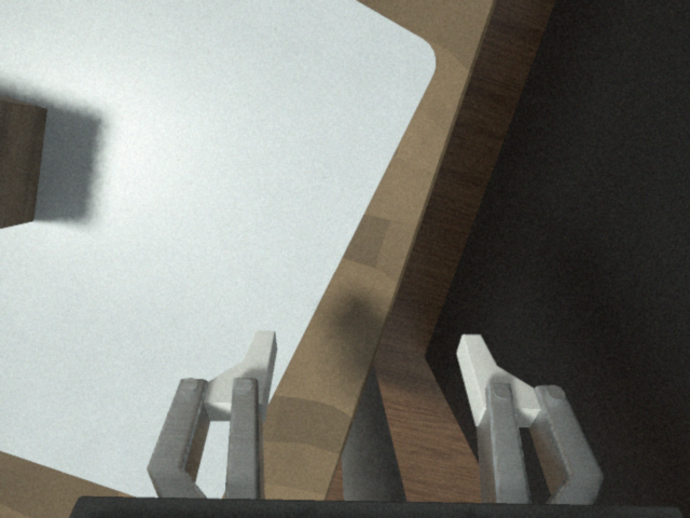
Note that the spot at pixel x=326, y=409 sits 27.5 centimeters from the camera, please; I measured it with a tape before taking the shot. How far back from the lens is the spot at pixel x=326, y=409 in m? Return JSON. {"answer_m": 0.275}
